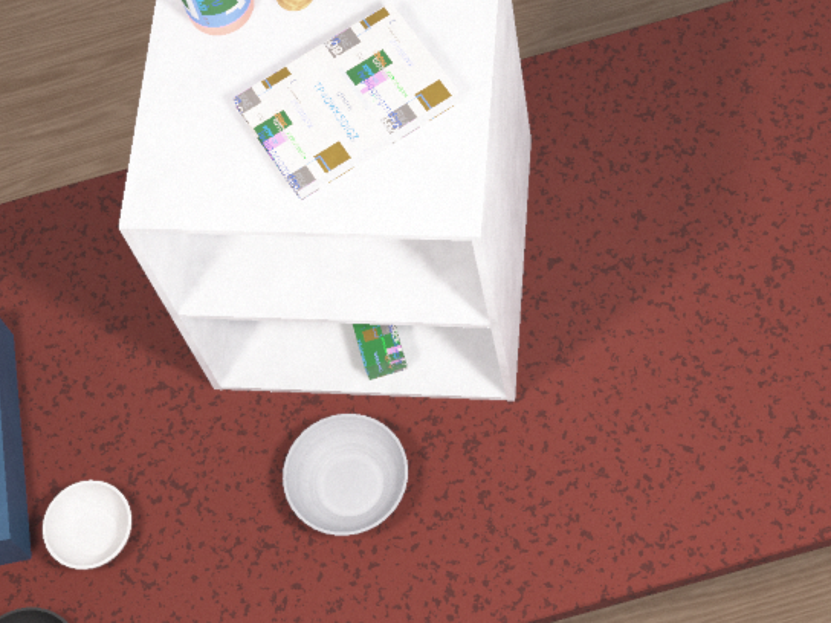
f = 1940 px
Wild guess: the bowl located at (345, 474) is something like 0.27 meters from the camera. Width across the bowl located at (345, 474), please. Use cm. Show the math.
Depth ≈ 200.9 cm
Opposite edges: (283, 474), (407, 474)
Apparent span = 407 - 283 = 124 px
Real span = depth × apparent span / focal length = 200.9 × 124 / 1940 = 12.8 cm
